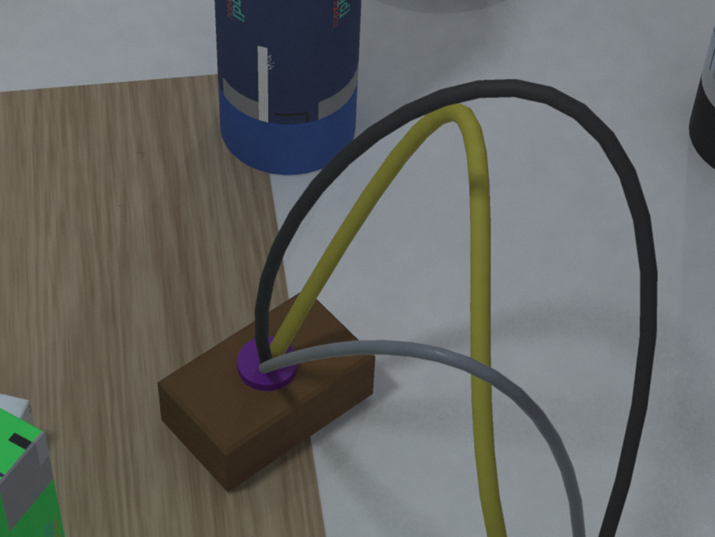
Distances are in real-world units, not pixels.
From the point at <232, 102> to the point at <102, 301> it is 12.7 centimeters.
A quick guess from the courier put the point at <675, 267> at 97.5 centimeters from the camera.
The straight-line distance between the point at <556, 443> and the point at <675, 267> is 38.8 centimeters.
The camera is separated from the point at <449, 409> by 86.3 centimeters.
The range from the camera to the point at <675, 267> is 92.4 centimeters.
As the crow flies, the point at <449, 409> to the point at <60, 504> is 19.4 centimeters.
